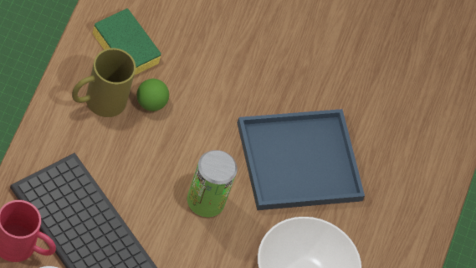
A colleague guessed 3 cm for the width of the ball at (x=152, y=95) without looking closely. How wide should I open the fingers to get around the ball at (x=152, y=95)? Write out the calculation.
Distance from the camera ≈ 397.2 cm
Edges: (141, 83), (164, 105)
Size in the image = sqrt((164 - 141)^2 + (105 - 83)^2) = 32 px
Focal length ≈ 2300 px
Physical size = distance from the camera * size in the image / focal length = 397.2 * 32 / 2300 = 5.5 cm
